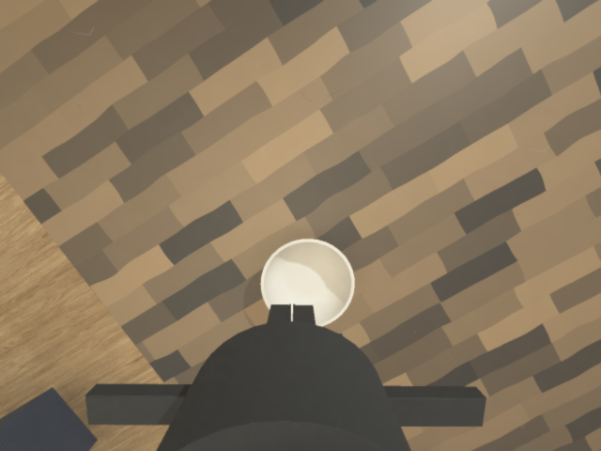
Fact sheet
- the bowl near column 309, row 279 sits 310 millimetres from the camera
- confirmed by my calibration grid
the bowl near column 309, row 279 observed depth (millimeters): 310
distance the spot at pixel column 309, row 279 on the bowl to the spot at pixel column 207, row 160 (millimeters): 187
